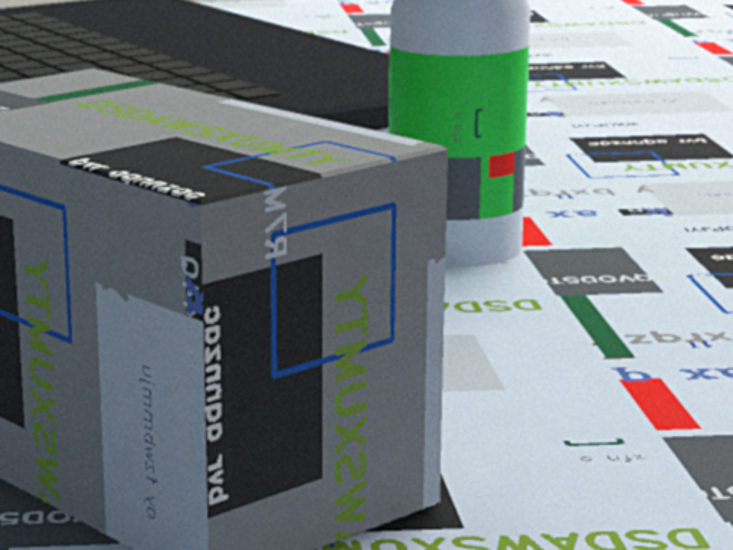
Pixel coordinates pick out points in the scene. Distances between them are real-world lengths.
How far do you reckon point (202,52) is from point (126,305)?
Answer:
~0.524 m
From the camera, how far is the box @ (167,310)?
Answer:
~0.354 m
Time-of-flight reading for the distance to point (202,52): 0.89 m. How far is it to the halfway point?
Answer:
0.445 m
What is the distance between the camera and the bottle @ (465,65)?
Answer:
~0.572 m
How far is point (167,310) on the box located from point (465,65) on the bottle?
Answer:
~0.234 m
